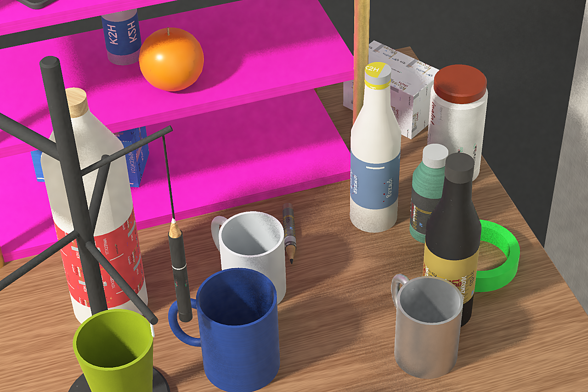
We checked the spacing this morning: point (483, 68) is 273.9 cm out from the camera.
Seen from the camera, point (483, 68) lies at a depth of 273.9 cm.
